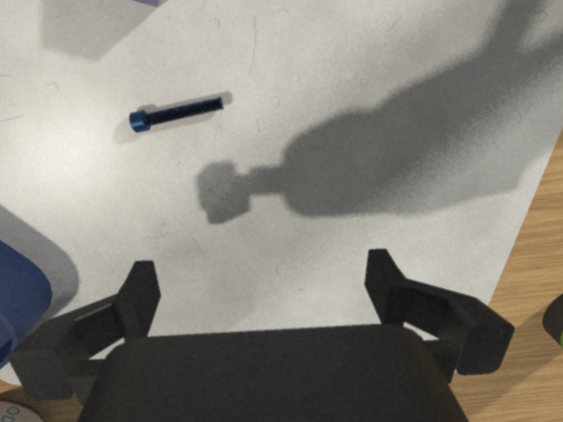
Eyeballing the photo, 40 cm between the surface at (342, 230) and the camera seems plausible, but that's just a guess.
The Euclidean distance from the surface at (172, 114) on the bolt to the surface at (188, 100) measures 1 cm.
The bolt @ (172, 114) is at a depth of 15 cm.
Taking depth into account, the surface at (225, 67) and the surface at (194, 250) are 10 cm apart.
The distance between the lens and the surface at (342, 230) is 19 cm.
